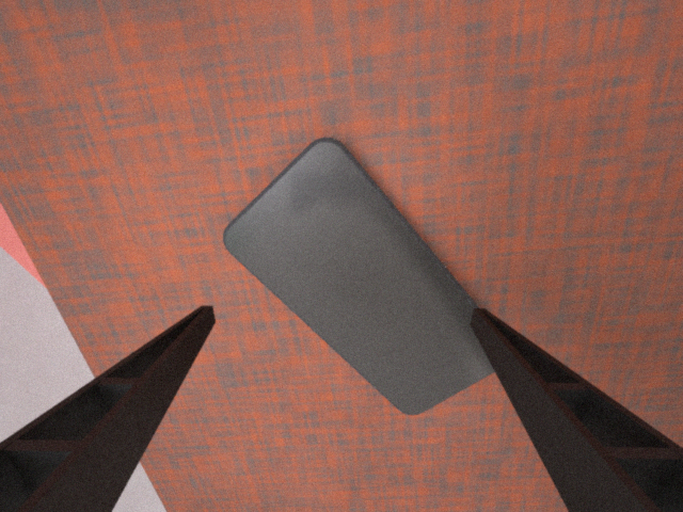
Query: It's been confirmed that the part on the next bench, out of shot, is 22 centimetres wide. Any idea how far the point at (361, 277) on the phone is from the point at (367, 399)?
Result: about 8.9 centimetres
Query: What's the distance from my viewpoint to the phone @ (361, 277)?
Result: about 15 centimetres
